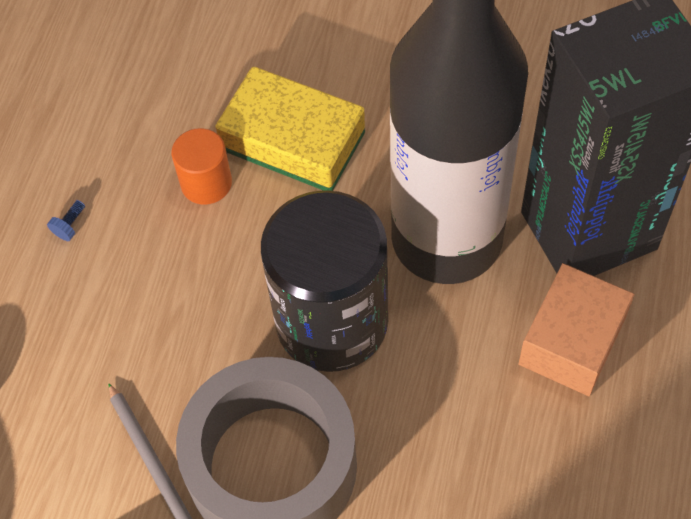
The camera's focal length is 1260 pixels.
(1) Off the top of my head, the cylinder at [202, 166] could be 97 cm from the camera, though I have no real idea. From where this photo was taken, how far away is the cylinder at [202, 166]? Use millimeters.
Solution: Somewhere near 839 millimeters.
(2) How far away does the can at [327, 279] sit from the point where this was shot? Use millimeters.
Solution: That's 721 millimeters.
